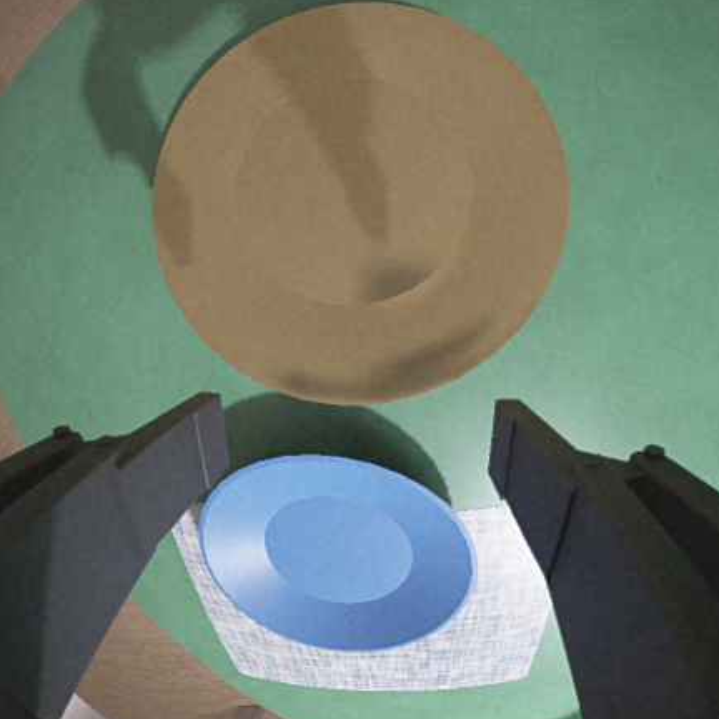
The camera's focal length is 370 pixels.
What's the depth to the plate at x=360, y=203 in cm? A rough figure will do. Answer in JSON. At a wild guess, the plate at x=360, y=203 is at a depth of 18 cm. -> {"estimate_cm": 16}
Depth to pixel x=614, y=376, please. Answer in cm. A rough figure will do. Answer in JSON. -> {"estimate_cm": 16}
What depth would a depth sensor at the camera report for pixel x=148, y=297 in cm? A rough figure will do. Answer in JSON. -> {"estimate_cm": 18}
